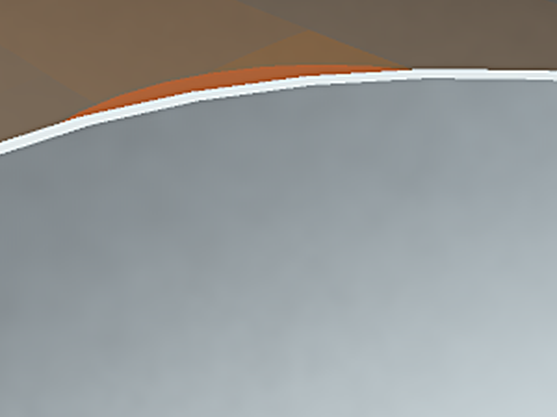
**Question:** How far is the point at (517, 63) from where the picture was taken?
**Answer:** About 655 mm.

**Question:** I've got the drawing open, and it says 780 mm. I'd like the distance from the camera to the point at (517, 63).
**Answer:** The answer is 780 mm.

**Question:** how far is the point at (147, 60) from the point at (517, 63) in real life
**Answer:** Straight line: 88 mm.

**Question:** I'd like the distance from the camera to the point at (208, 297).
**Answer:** 554 mm.

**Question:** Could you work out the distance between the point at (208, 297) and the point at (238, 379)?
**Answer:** 15 mm

